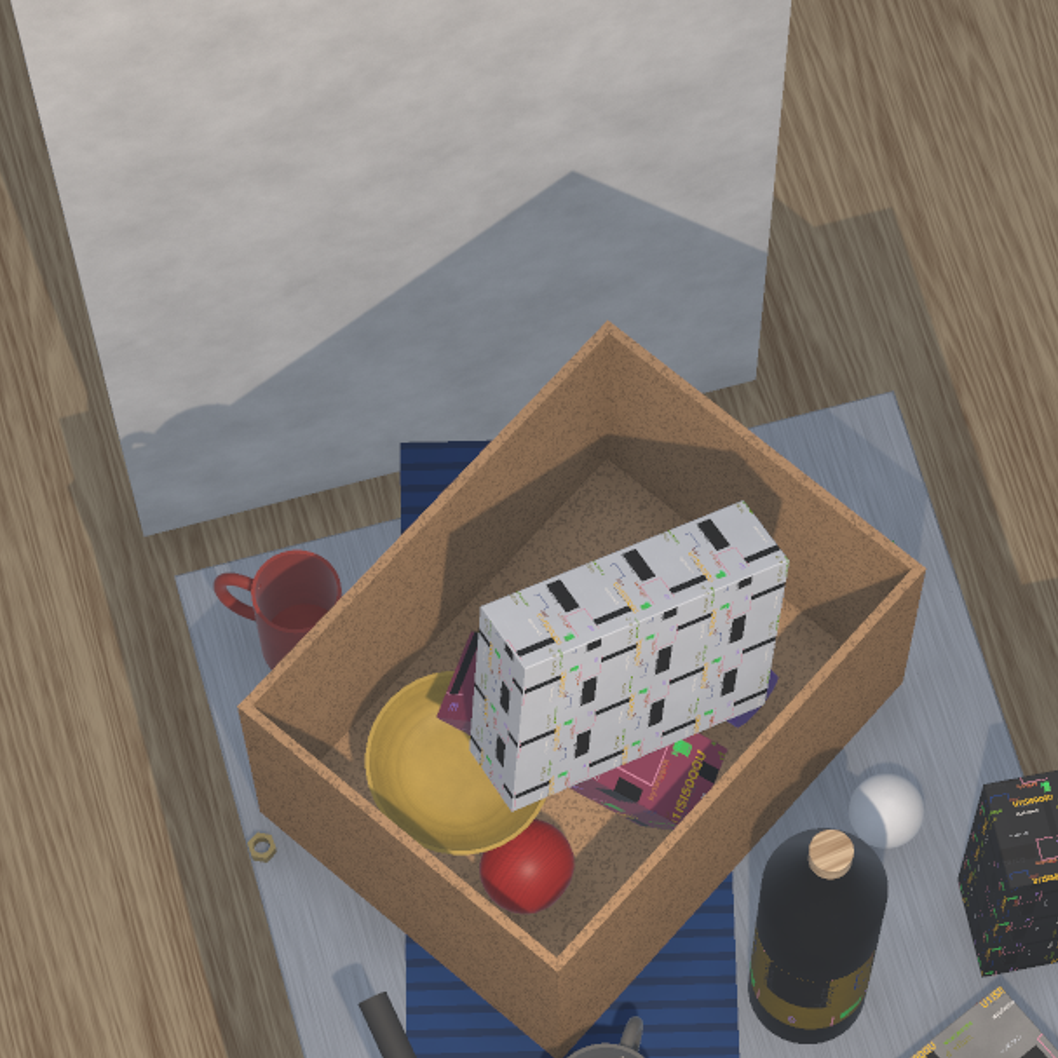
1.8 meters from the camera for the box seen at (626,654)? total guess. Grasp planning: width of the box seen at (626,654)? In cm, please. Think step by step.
Distance from the camera: about 285.2 cm
Endpoints: (473, 718), (783, 587)
Span in the image = sqrt((783 - 473)^2 + (718 - 587)^2) = 337 px
Focal length: about 4100 px
Physical span = distance from the camera * span in the image / focal length = 285.2 * 337 / 4100 = 23.4 cm
